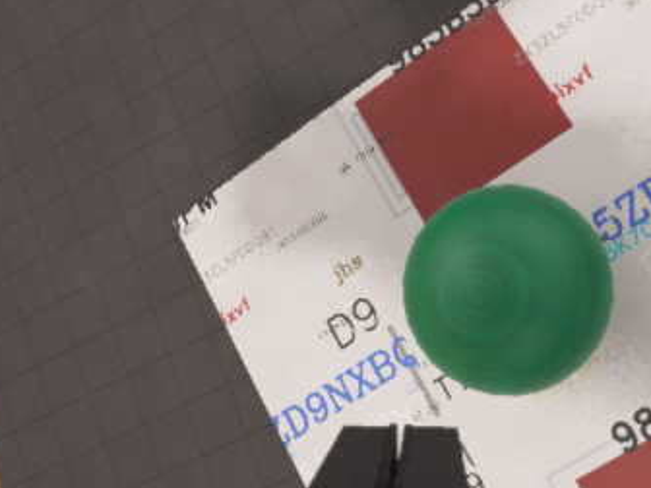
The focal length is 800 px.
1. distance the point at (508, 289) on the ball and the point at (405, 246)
87 millimeters
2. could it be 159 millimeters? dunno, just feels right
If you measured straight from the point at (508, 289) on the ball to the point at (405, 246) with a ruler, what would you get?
87 millimeters
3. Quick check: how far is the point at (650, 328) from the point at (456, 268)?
84 millimeters
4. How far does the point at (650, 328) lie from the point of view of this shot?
262 millimeters
